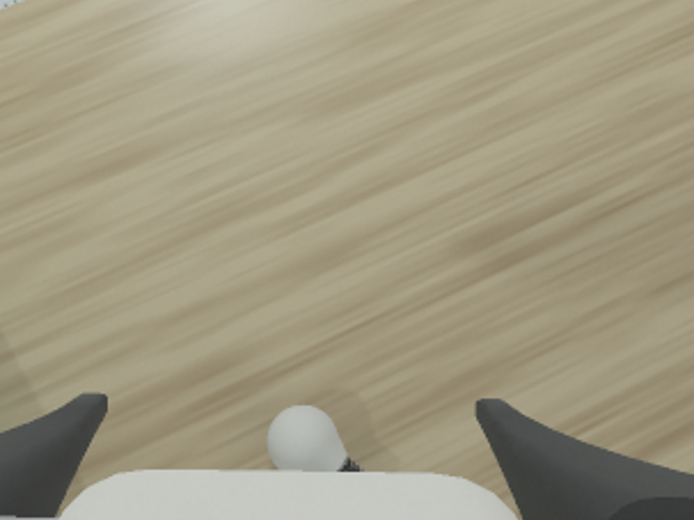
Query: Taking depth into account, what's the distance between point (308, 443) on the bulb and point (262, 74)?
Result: Approximately 143 mm
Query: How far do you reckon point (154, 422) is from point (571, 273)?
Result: Approximately 164 mm
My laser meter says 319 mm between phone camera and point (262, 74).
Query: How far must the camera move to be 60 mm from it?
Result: 259 mm
